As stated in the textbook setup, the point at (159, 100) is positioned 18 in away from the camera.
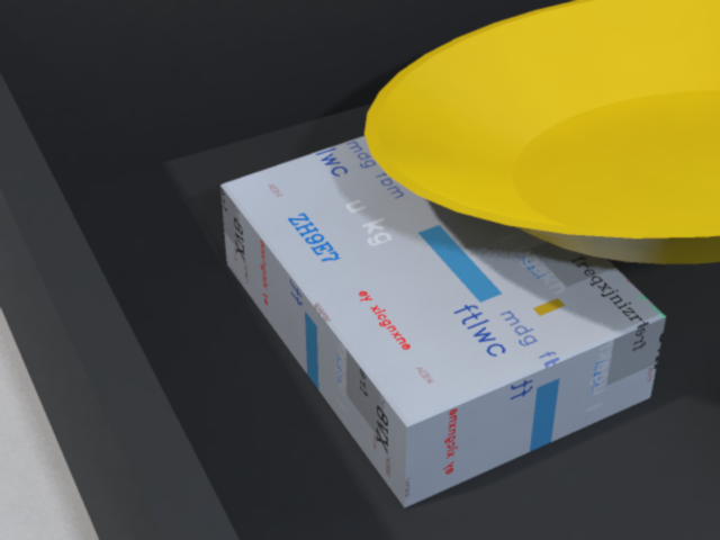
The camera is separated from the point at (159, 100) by 18 in.
